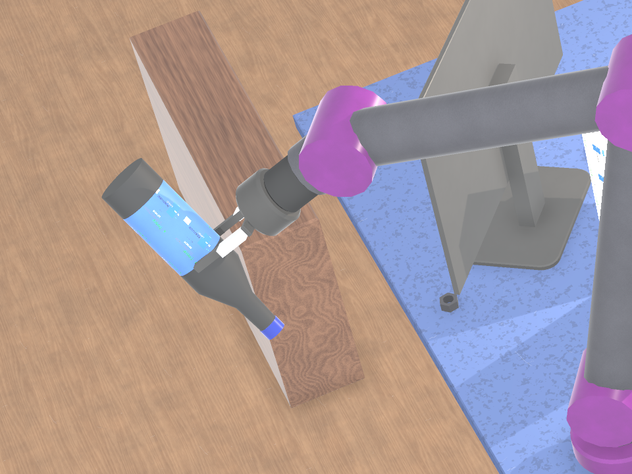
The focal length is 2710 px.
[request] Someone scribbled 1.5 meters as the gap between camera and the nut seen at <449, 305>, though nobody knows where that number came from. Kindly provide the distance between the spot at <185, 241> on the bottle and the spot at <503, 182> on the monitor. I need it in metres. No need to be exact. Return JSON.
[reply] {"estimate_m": 0.6}
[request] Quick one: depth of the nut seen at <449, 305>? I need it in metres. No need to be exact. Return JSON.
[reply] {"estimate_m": 4}
